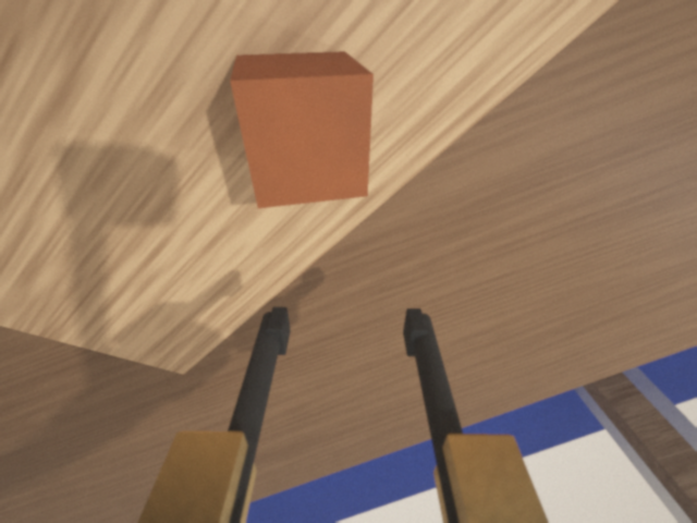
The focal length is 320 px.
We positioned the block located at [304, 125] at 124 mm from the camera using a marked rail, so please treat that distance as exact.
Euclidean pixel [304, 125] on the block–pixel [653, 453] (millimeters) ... 1811
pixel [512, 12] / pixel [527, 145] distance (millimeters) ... 81
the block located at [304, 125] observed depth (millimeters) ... 124
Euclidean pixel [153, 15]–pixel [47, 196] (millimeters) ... 110
